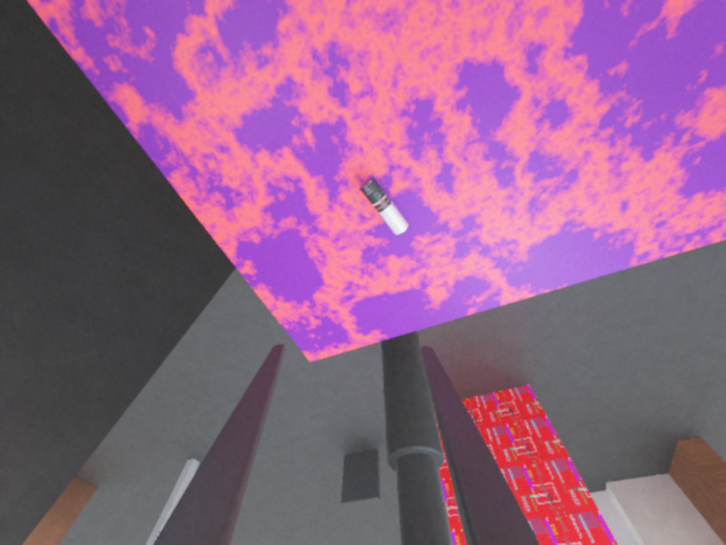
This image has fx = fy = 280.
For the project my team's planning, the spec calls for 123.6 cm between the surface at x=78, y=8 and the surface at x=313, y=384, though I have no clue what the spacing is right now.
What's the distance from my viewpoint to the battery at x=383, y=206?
~22.5 cm
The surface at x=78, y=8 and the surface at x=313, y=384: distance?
~138.4 cm
